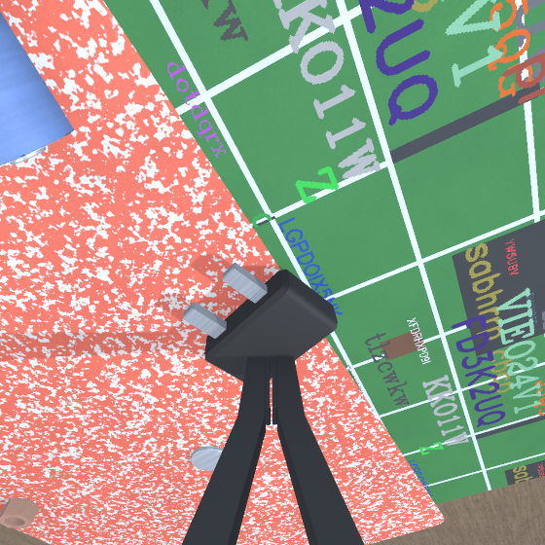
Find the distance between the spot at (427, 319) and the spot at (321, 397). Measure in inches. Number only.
2.4

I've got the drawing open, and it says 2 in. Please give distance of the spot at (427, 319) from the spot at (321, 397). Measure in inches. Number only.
2

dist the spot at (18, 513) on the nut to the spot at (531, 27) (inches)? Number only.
10

